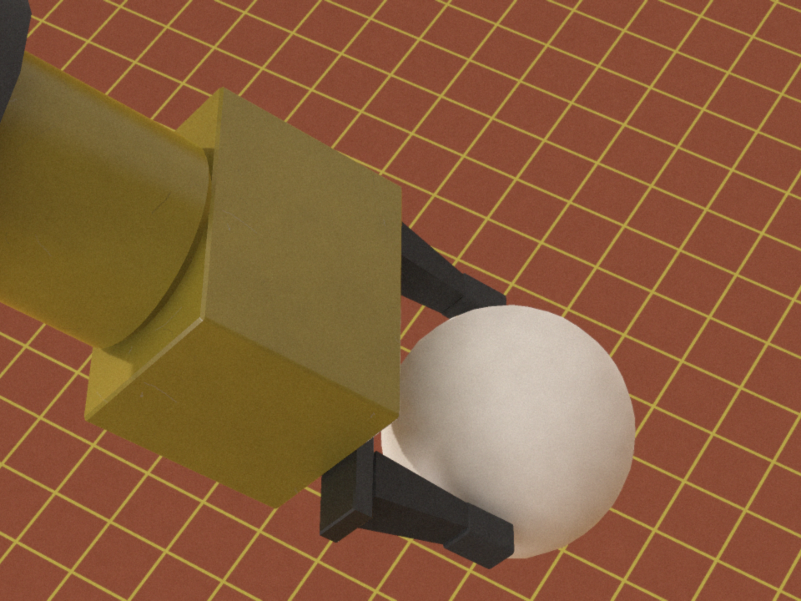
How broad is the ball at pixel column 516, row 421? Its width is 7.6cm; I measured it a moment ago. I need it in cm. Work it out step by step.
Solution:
Real size = 7.6 cm (as stated)
No estimate is needed, so the answer is 7.6 cm.
